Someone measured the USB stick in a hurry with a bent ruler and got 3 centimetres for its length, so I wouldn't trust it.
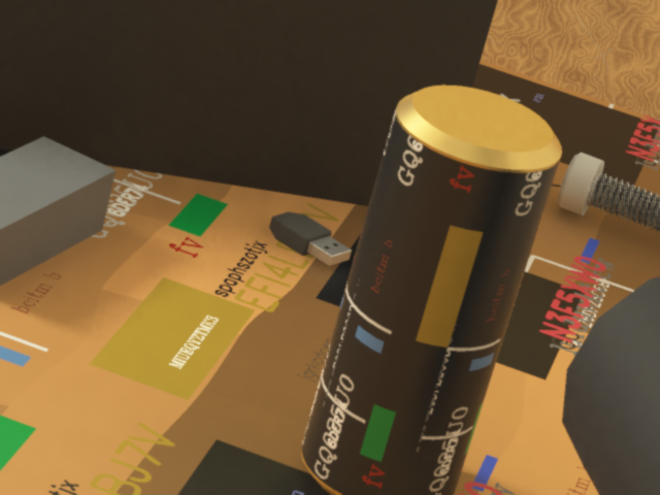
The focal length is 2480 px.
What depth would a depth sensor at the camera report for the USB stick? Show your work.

Actual size ≈ 3.3 cm
Edges: (273, 216), (344, 260)
Size in the image = √((344 - 273)² + (260 - 216)²) = 84 px
Distance = focal length · actual size / size in the image = 2480 · 3.3 / 84 = 97.4 cm
